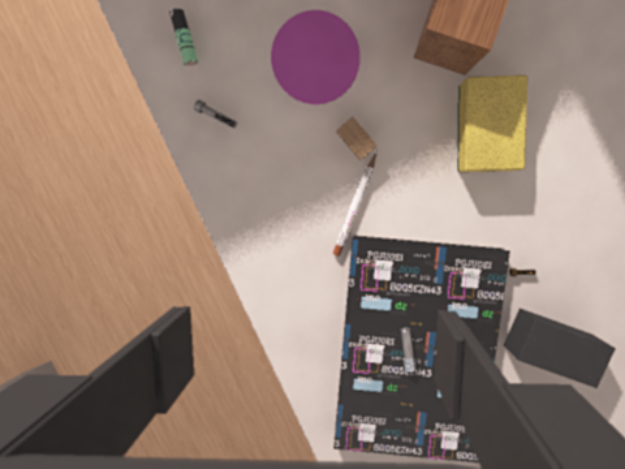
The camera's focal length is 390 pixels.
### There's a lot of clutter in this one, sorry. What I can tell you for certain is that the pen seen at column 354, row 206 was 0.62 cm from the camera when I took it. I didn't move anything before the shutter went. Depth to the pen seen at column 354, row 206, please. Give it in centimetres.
About 40.1 cm, going by the photo. Is 0.62 cm a typo?

